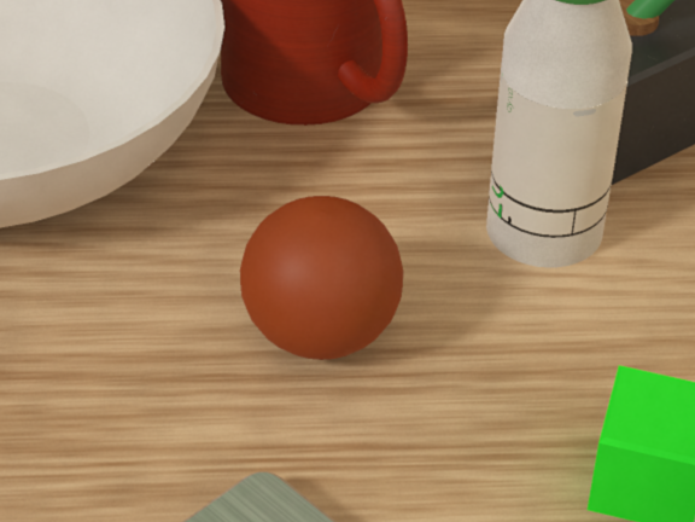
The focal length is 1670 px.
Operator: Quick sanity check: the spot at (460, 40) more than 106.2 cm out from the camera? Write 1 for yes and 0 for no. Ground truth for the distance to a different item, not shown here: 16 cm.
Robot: 0
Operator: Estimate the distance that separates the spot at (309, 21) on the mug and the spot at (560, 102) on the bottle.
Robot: 12.6 cm
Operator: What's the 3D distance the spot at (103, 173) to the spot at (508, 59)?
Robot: 14.8 cm
